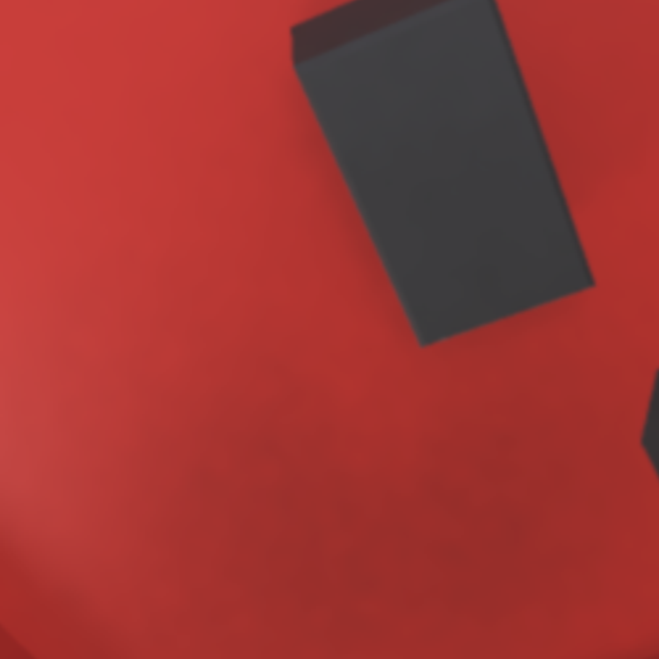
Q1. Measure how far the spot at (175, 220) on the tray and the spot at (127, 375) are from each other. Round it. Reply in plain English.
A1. roughly 4 cm

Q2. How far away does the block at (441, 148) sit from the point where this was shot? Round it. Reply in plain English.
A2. I'd say 17 cm.

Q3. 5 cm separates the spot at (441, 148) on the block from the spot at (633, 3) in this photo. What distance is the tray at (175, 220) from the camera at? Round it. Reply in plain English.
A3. The depth is 20 cm.

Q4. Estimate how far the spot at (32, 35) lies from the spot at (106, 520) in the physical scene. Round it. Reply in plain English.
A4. 12 cm

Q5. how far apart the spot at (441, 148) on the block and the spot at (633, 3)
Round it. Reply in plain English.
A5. That's given as 5 cm.

